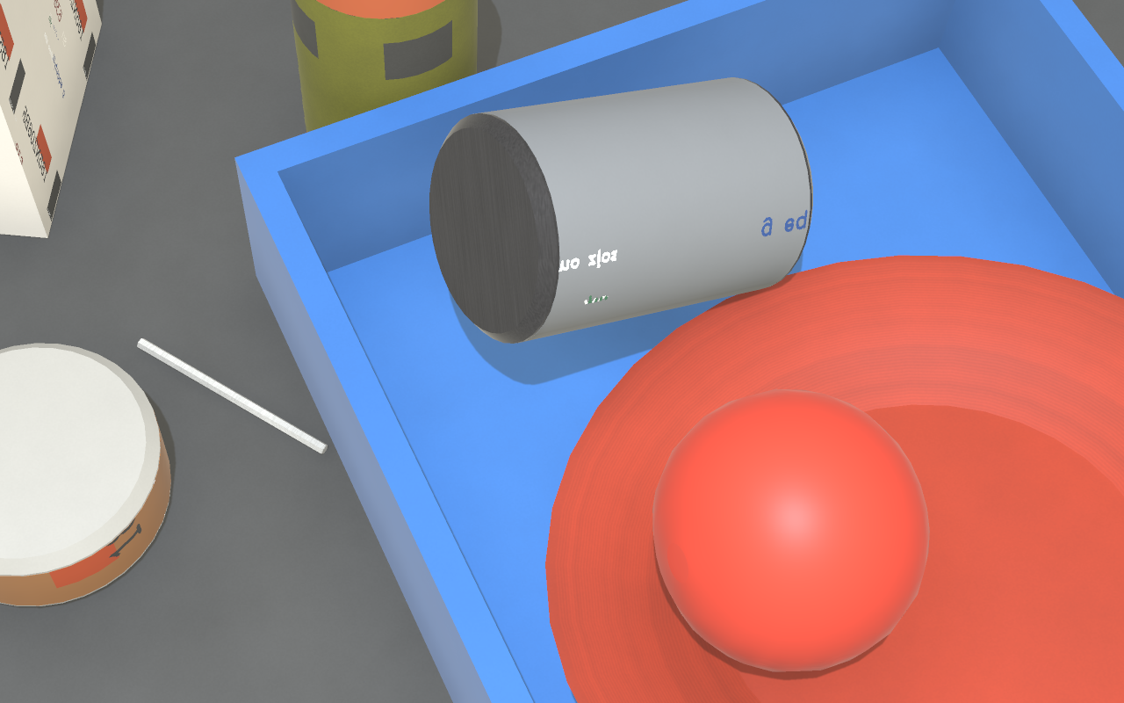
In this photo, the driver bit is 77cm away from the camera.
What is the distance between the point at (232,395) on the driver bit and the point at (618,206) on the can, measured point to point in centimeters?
20cm.
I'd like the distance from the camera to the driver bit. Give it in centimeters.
77cm.
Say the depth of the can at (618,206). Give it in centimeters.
67.1cm.
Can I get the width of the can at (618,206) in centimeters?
8.5cm.
